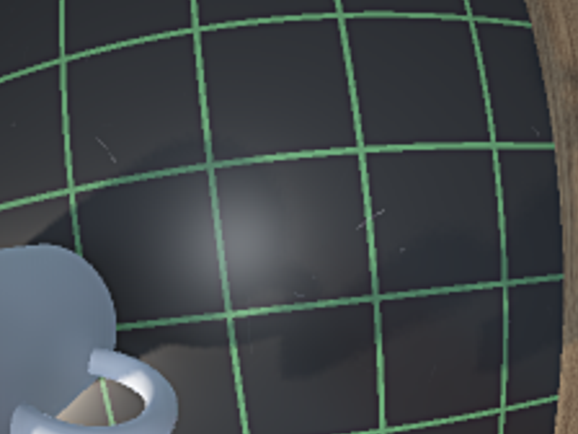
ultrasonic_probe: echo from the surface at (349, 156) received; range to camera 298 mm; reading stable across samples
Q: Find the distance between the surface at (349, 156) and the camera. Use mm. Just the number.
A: 298
